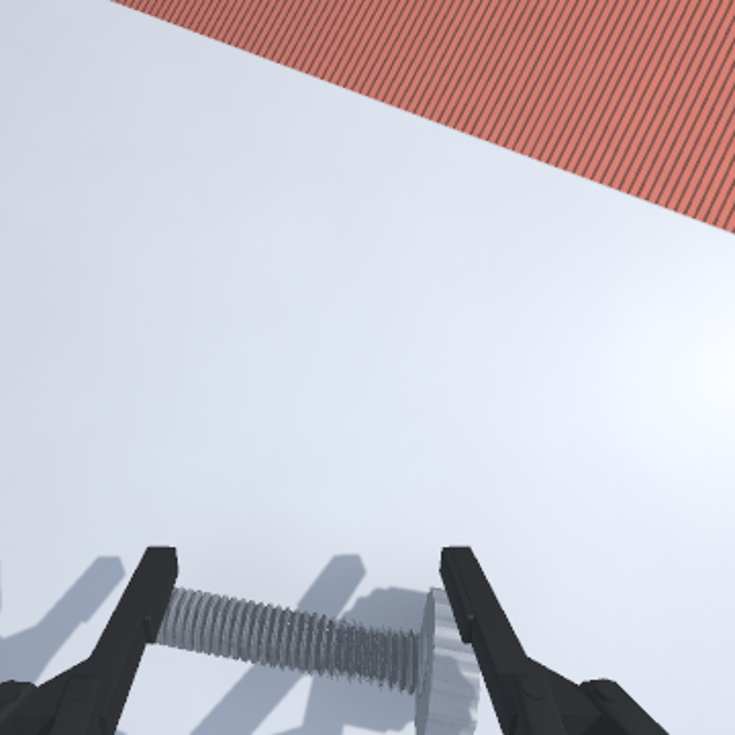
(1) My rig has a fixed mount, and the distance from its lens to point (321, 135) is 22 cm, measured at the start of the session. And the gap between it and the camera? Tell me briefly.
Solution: Point (321, 135) is at a depth of 22 cm.
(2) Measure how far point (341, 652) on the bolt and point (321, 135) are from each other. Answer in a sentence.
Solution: A string stretched from point (341, 652) on the bolt to point (321, 135) would measure 19 cm.
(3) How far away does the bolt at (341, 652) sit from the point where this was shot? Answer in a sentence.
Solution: Relative to the camera, the bolt at (341, 652) sits at a depth of 15 cm.
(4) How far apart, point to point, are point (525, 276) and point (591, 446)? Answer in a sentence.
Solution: Taking depth into account, point (525, 276) and point (591, 446) are 7 cm apart.
